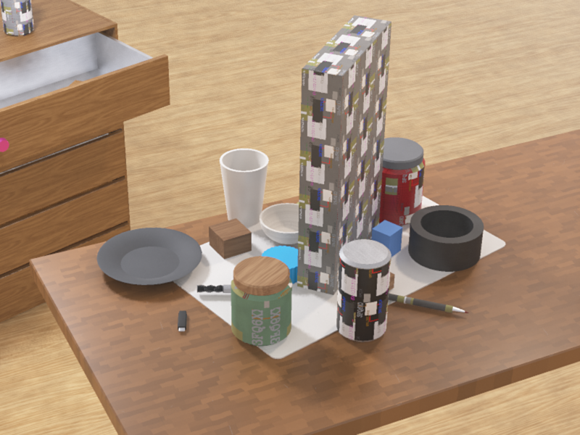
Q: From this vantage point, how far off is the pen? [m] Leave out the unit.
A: 1.63
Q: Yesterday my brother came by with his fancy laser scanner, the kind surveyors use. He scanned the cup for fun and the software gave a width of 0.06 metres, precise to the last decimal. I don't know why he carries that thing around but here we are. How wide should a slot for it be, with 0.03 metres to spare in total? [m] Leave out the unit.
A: 0.09
